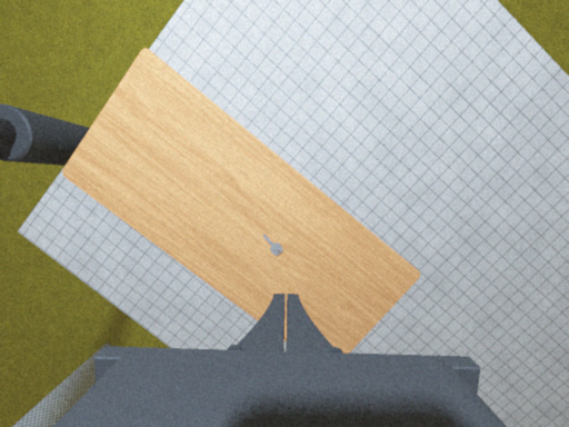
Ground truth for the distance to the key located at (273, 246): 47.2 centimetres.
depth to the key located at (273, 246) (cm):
47.2
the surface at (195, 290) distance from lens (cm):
49.3
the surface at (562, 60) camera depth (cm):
137.8
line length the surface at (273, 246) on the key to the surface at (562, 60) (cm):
214.4
